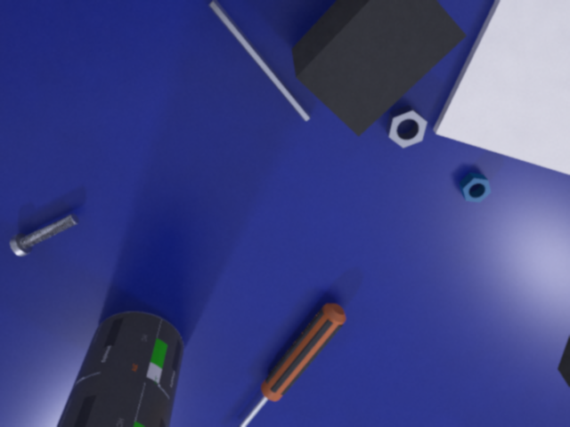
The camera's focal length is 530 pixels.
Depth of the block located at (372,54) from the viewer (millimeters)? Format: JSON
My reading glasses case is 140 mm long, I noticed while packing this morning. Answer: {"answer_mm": 193}
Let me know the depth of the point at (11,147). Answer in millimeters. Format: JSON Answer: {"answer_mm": 256}
